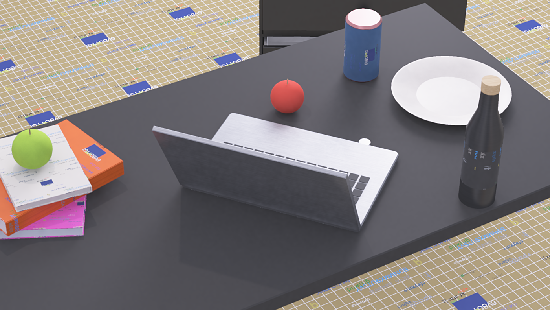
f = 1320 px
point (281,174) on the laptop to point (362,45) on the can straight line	0.47 m.
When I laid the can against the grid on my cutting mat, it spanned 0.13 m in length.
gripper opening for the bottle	0.06 m.
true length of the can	0.13 m.
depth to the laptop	1.93 m.
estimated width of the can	0.06 m.
